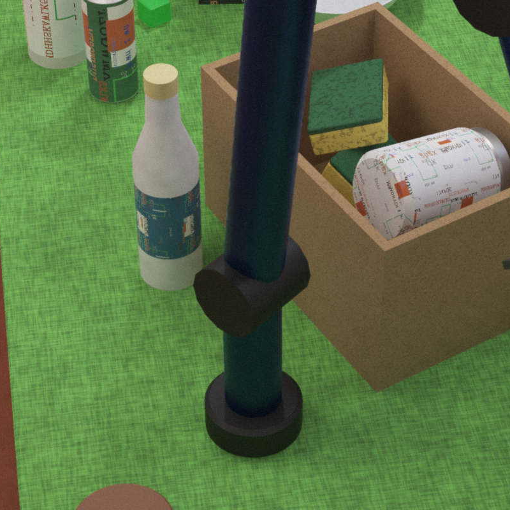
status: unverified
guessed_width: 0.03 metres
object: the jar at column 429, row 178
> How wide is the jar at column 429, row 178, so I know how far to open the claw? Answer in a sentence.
For the jar at column 429, row 178, the width is 0.07 metres.
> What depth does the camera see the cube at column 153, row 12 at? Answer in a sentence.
The depth of the cube at column 153, row 12 is 1.91 metres.
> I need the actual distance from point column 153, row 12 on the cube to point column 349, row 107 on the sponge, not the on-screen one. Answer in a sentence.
Between point column 153, row 12 on the cube and point column 349, row 107 on the sponge, the distance is 0.42 metres.
